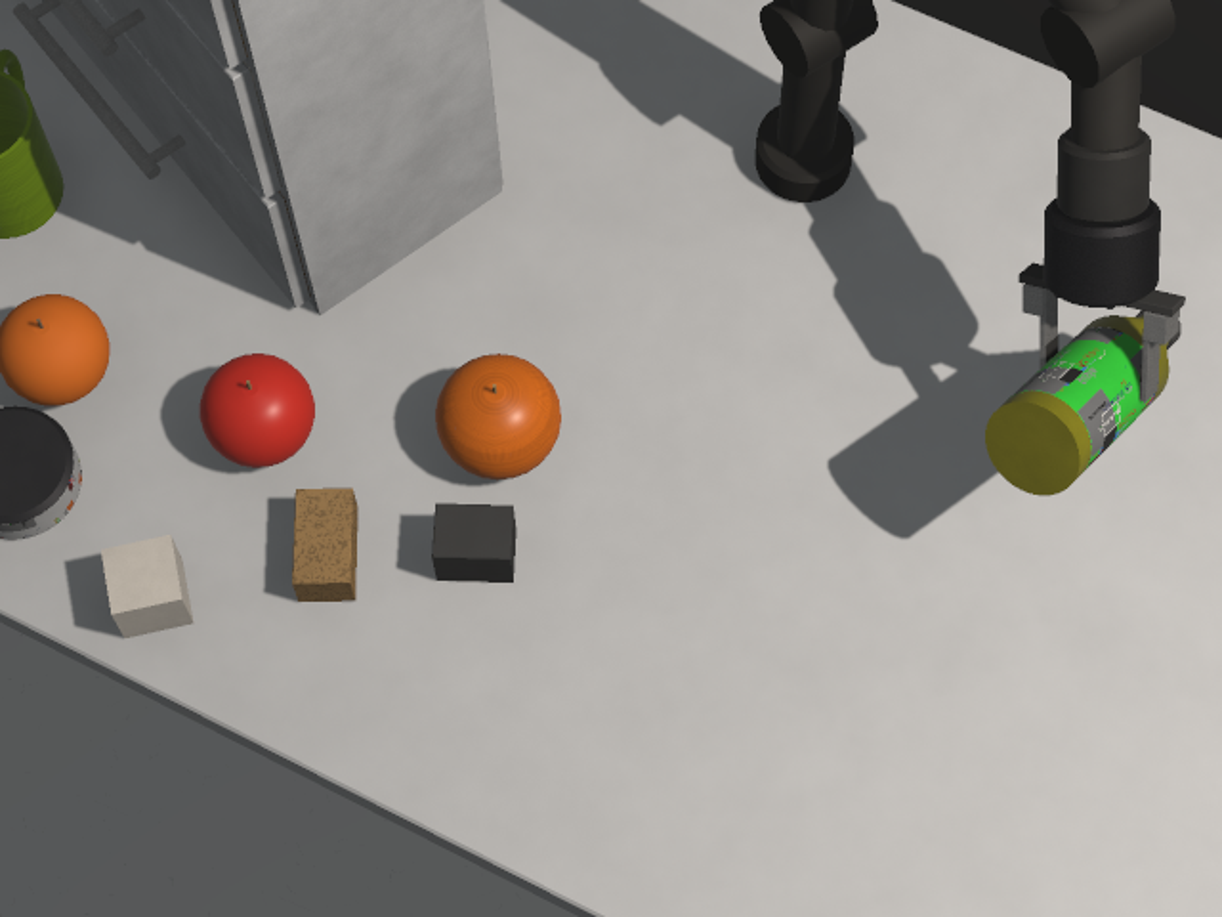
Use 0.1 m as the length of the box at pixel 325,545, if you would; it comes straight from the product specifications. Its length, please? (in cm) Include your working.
Physical size ≈ 10.0 cm (from the question)
There's nothing to calculate: the length is 10.0 cm.
